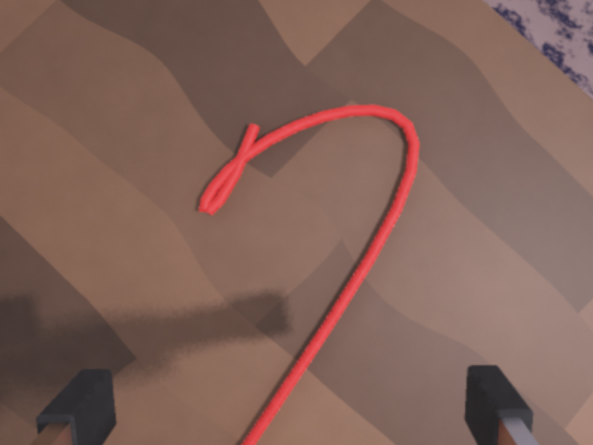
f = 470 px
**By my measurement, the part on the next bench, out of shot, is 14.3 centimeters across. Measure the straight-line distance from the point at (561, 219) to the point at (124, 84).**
20.3 centimeters

